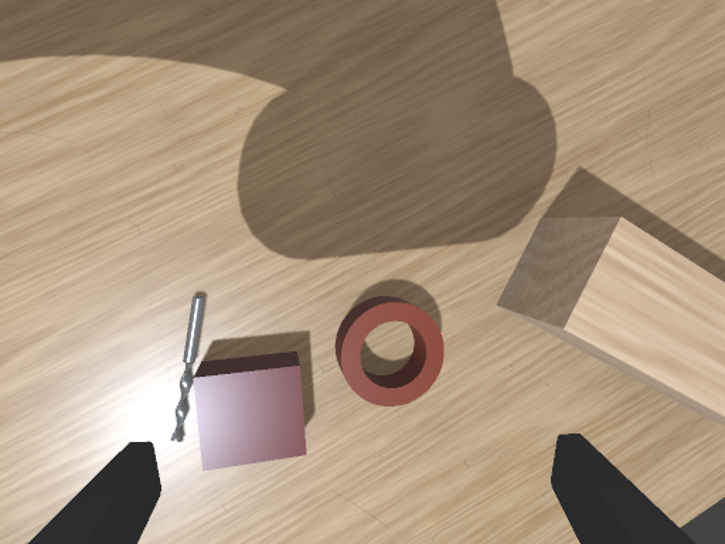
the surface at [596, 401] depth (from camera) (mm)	263
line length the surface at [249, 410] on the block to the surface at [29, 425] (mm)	99
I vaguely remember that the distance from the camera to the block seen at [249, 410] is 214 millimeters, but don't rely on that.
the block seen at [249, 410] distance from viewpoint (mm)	200
